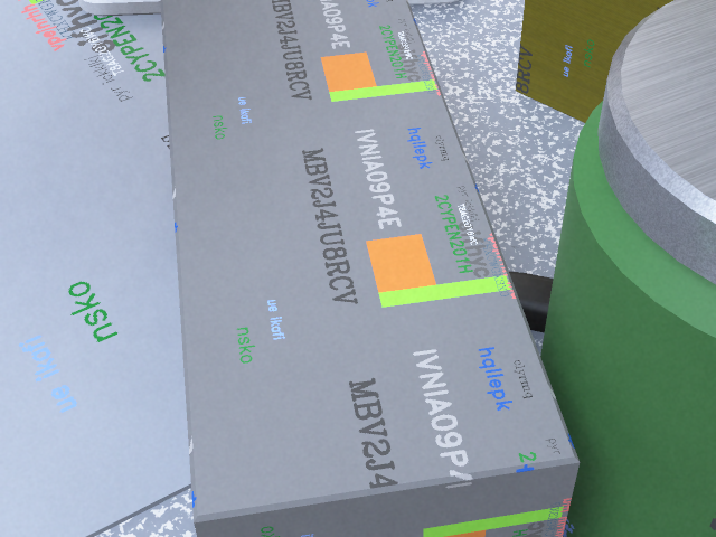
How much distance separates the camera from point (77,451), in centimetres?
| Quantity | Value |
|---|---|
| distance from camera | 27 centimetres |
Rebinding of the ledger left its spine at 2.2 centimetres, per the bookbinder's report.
The distance from the camera to point (77,451) is 27 centimetres.
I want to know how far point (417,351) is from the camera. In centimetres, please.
In camera coordinates, point (417,351) has a depth of 20 centimetres.
